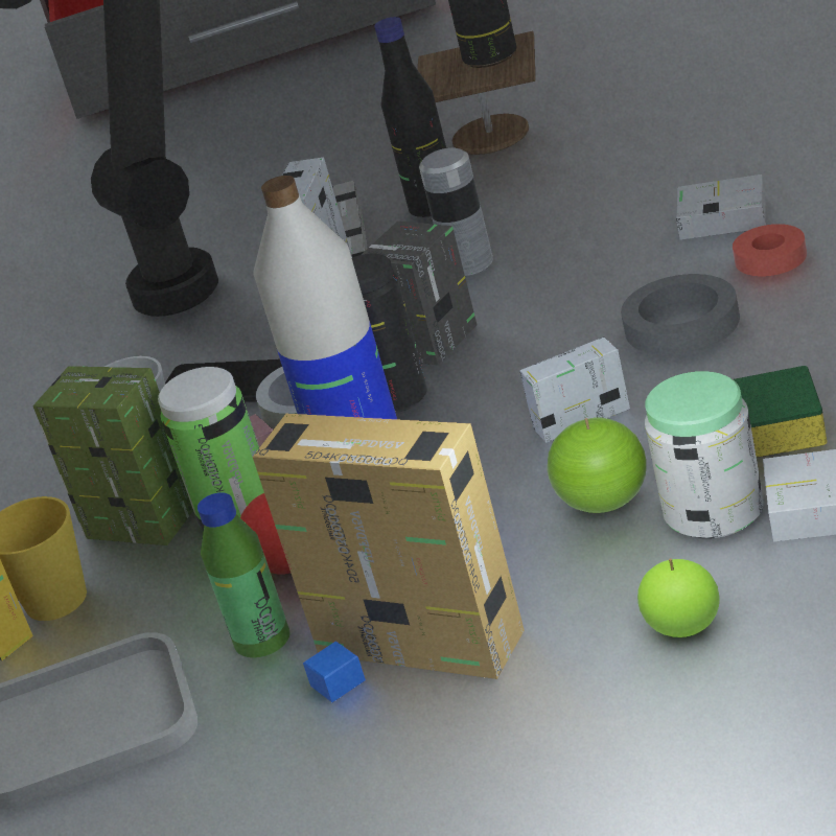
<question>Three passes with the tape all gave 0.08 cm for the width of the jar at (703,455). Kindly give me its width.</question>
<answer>It looks closer to 0.08 m, so I'd double-check that 0.08 cm.</answer>
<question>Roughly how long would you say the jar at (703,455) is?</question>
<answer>Somewhere around 0.14 m.</answer>
